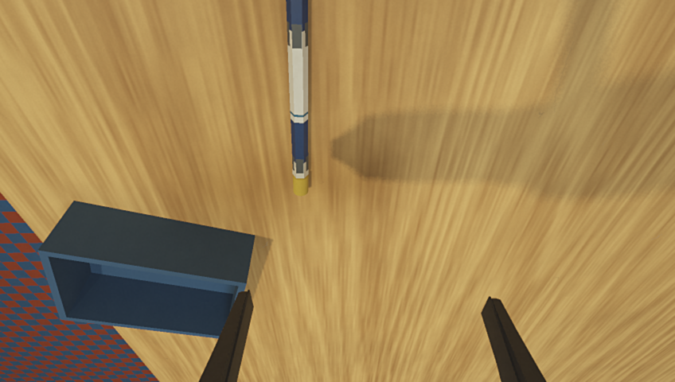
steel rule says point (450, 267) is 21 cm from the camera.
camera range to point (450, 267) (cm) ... 21
